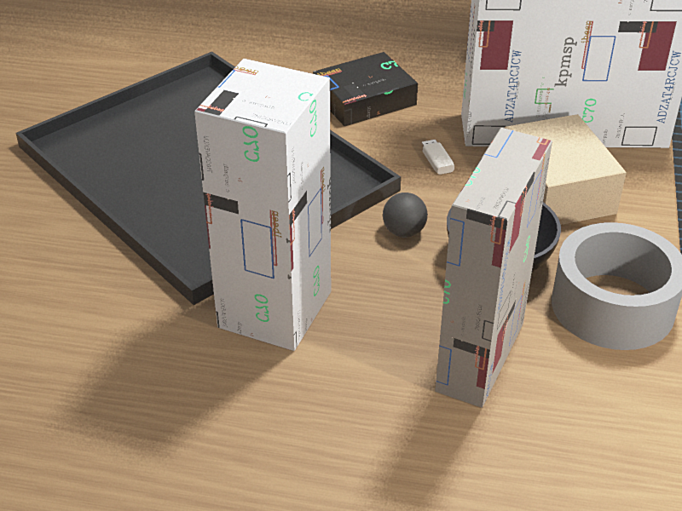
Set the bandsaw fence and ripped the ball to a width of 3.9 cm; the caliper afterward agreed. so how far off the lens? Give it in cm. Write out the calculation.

Actual size ≈ 3.9 cm, as given
Edge pixels: (383, 215), (427, 215)
Apparent size = 427 − 383 = 44 px
Focal length ≈ 1070 px
Distance = focal length × actual size ÷ apparent size = 1070 × 3.9 ÷ 44 = 94.8 cm
